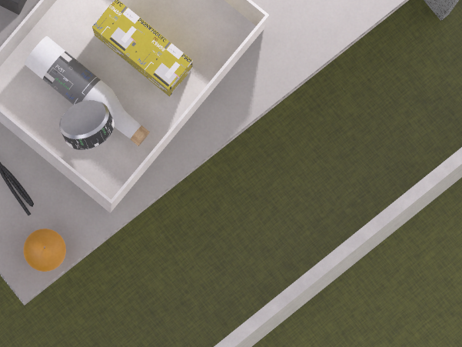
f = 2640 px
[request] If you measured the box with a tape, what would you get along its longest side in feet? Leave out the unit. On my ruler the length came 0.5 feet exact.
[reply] 0.5
